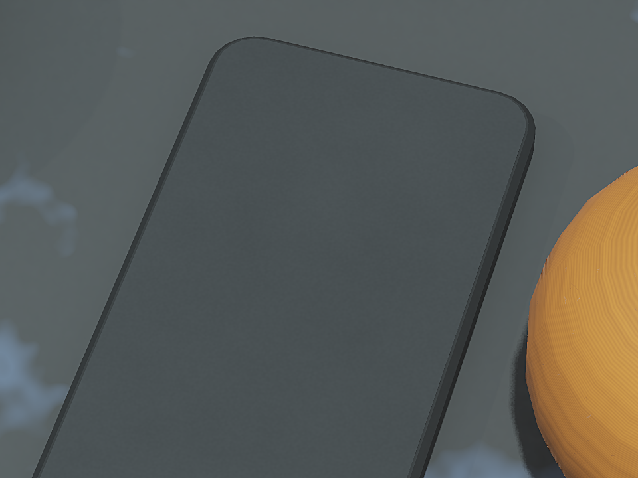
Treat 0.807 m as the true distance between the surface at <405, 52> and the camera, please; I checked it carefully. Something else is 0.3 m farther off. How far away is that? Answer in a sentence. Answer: That comes to 1.107 m.
